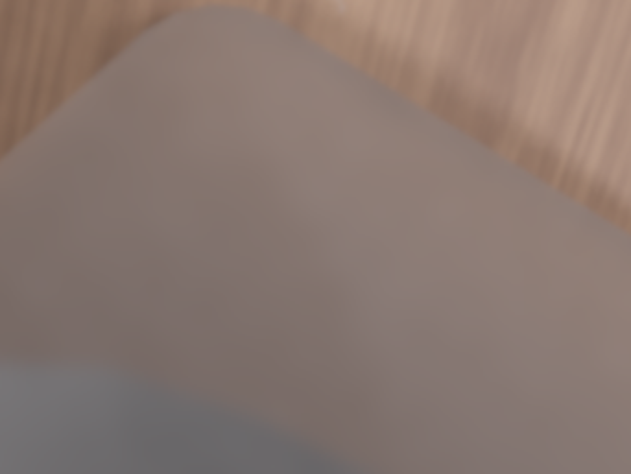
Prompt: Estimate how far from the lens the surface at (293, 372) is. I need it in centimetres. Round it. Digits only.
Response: 3

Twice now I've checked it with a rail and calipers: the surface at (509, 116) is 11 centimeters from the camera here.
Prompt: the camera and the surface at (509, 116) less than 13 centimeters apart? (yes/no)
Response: yes

